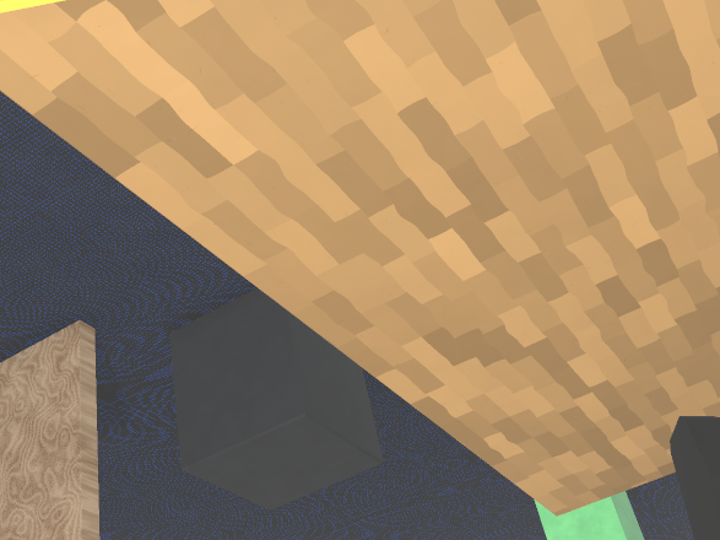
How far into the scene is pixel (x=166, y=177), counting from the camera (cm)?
The depth is 60.9 centimetres.
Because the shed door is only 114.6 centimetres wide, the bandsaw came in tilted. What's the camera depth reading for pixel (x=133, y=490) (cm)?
About 265.9 centimetres.
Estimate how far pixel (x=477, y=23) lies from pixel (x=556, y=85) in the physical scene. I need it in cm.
Just about 8.4 centimetres.
